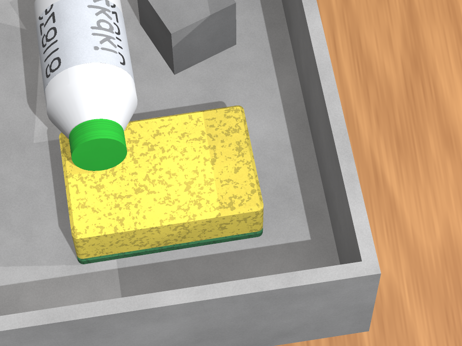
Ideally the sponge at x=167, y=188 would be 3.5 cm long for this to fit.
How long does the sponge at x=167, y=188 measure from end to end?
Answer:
10.4 cm.
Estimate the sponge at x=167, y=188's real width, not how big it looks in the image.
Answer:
7.5 cm.
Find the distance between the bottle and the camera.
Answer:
74.1 cm.
